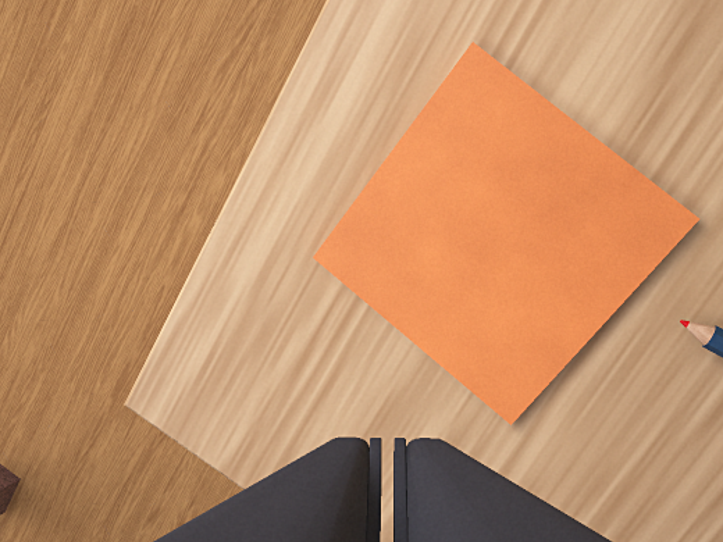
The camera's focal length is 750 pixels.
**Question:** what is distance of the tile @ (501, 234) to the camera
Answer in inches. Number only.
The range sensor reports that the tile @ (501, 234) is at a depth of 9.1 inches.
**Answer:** 9.1

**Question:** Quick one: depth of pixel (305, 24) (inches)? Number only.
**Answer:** 38.5

